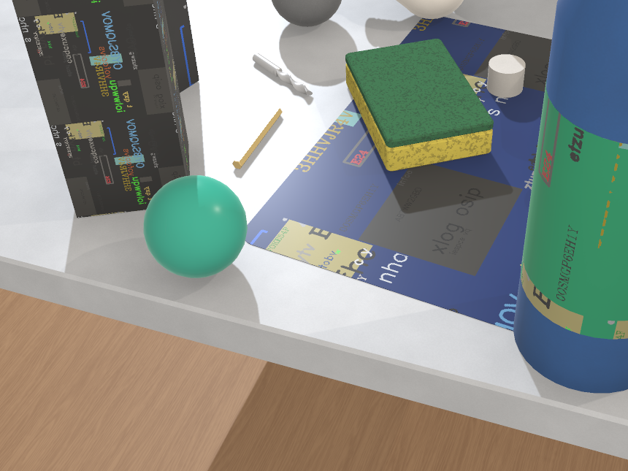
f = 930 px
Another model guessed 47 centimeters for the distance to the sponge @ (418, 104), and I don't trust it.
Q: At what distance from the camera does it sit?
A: Approx. 59.5 centimeters.
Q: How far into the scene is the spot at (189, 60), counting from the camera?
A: Approx. 65.8 centimeters.
